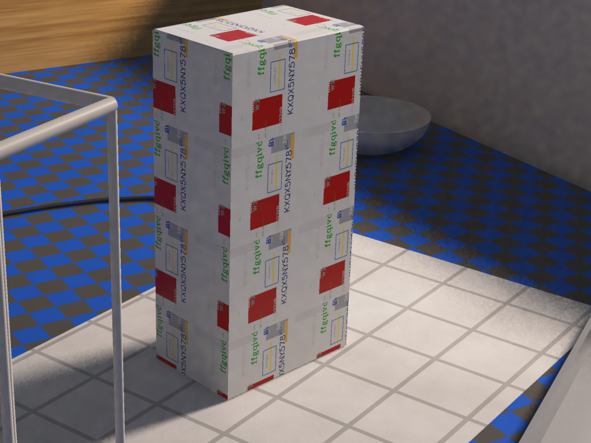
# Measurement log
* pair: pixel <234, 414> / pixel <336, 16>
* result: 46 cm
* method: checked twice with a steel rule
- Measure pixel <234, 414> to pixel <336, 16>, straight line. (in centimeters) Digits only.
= 46
